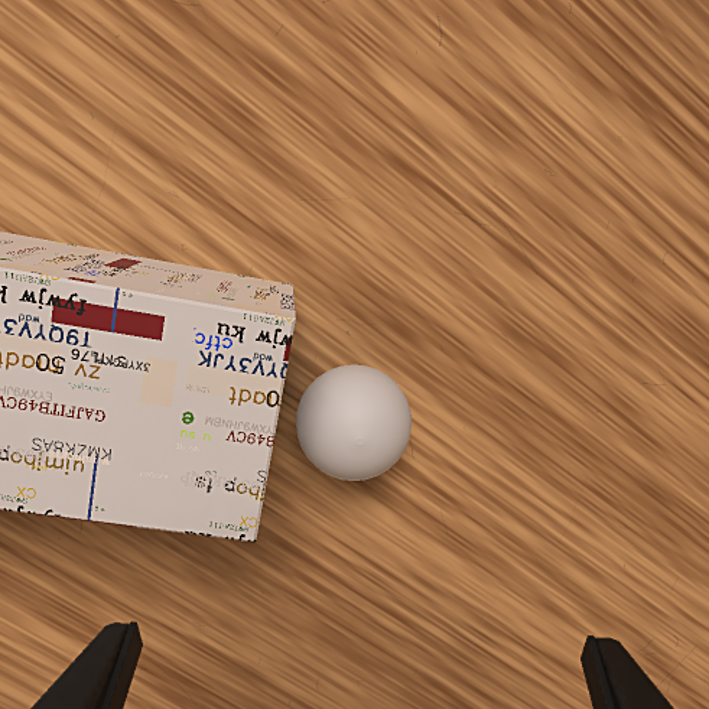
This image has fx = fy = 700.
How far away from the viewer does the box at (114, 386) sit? Approximately 17.4 cm
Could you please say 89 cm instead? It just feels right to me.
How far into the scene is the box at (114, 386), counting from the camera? Approximately 17.4 cm
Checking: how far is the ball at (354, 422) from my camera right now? Approximately 22 cm
